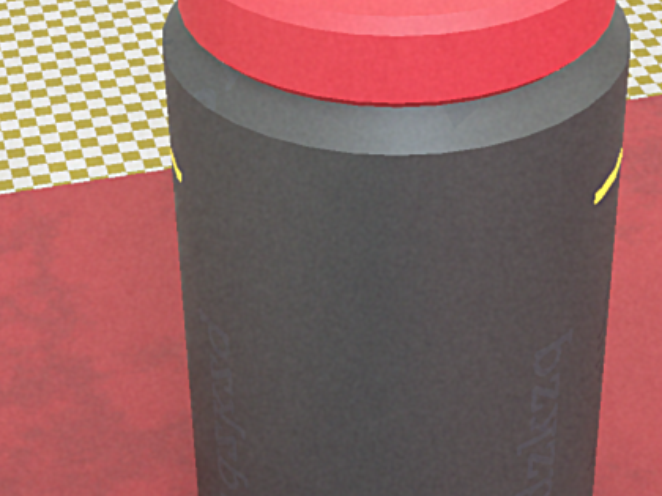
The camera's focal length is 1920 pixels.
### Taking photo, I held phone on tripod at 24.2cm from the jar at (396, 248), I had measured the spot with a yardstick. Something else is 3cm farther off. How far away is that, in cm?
It works out to 27.2cm.

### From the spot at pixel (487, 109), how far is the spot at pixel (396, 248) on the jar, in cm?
Straight line: 2.1cm.

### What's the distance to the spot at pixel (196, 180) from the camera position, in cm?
That's 25.4cm.

